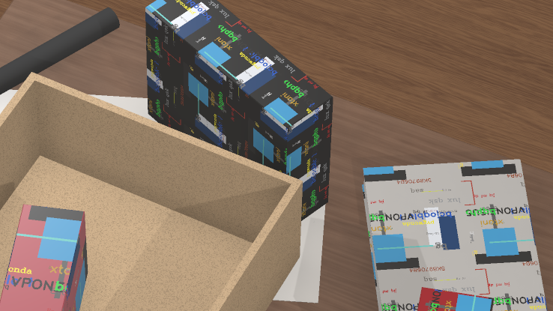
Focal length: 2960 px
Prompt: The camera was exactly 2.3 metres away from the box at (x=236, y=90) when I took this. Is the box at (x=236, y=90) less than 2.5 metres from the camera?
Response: Yes

